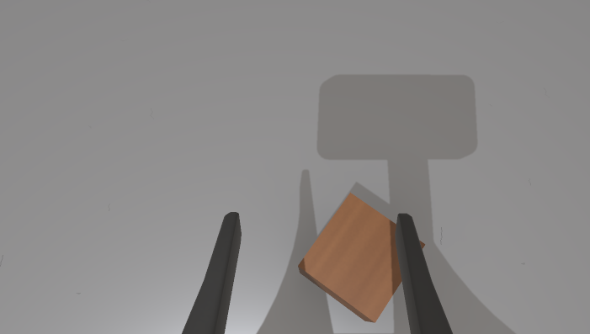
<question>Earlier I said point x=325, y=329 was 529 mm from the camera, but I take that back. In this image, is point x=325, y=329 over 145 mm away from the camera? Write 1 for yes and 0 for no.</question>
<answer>1</answer>
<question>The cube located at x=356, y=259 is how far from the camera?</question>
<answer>roughly 151 mm</answer>
